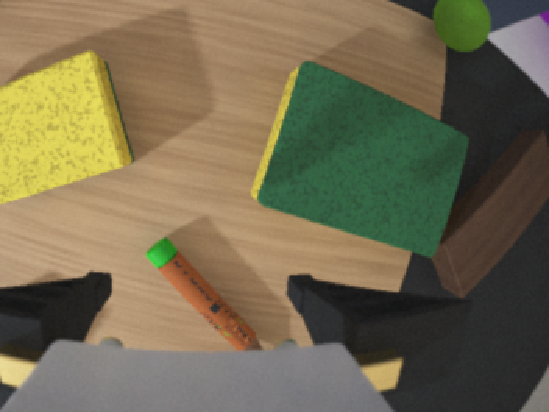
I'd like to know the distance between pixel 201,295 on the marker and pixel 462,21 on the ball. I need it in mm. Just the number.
214
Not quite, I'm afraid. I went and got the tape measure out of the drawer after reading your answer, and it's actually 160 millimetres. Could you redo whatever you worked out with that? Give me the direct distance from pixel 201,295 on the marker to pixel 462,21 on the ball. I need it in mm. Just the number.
160
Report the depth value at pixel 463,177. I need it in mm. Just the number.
162
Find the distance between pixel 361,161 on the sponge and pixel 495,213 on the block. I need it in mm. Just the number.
85
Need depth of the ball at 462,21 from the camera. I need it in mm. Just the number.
121
